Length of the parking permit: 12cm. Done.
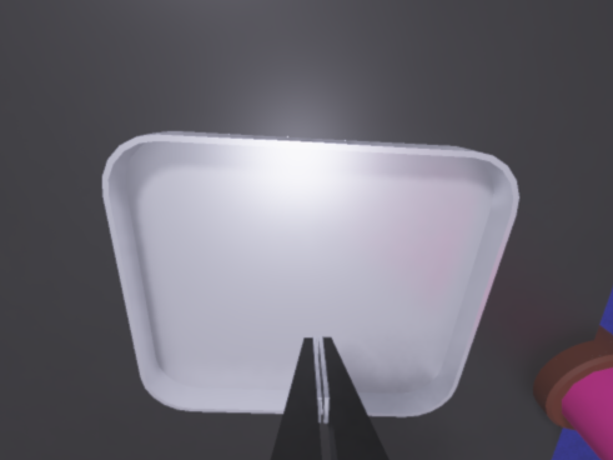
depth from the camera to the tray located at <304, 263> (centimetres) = 24
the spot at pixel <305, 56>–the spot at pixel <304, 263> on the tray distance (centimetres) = 13
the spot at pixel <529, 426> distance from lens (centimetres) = 31
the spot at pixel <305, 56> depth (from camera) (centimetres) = 19
